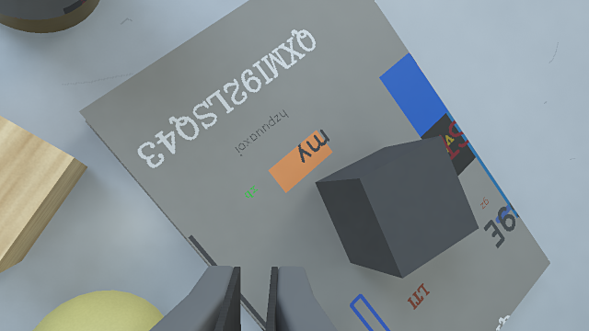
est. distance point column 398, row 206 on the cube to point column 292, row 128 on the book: 2.4 inches
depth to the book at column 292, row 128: 7.7 inches
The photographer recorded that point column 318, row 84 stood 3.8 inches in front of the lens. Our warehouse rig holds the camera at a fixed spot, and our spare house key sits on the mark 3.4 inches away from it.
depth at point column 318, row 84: 3.8 inches
